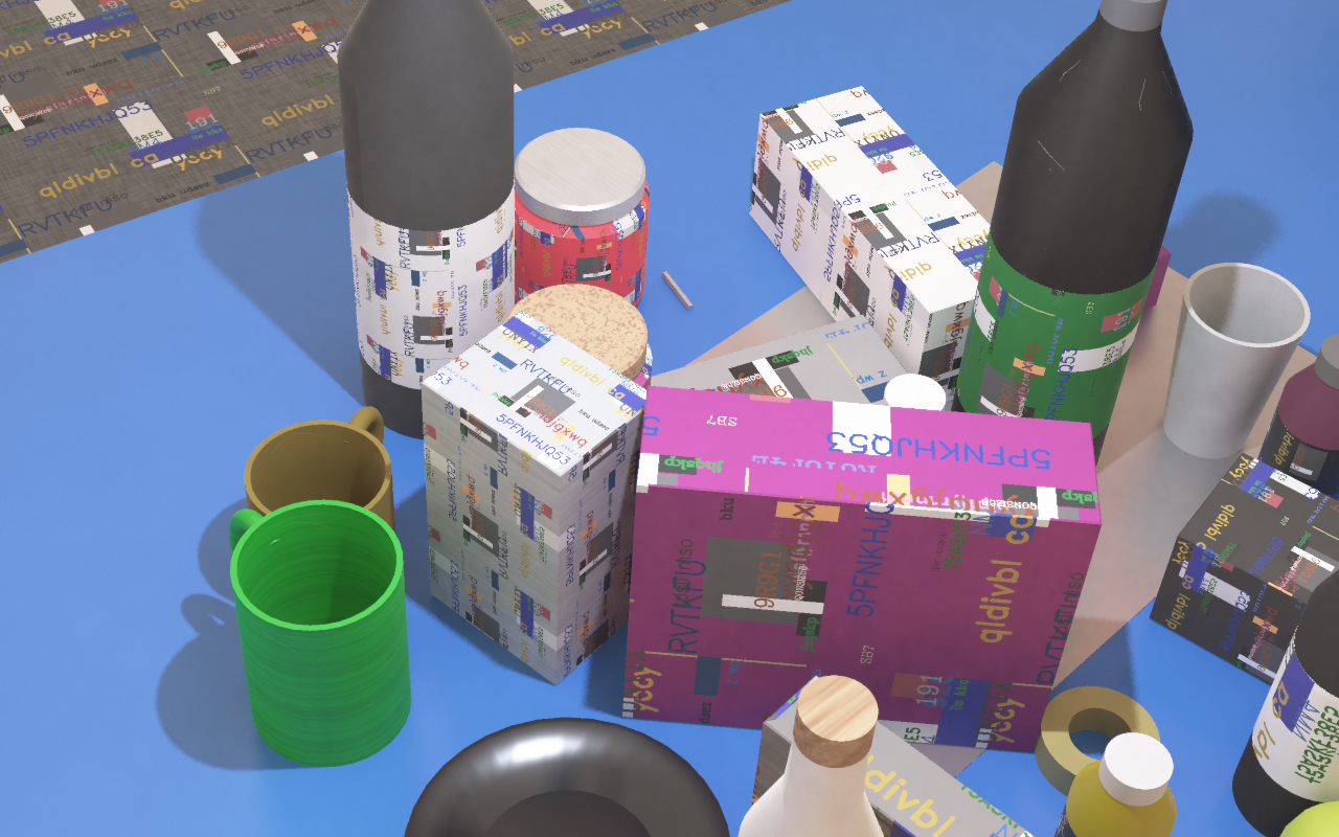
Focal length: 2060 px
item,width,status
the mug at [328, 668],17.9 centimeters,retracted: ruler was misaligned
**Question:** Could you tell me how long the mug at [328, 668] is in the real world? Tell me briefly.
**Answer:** Around 13.1 centimeters, longest side.

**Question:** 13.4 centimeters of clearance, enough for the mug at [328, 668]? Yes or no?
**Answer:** yes

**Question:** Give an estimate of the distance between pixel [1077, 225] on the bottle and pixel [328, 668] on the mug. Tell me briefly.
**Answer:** approx 42.1 centimeters

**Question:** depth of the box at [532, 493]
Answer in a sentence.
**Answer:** The box at [532, 493] sits about 96 centimeters away.

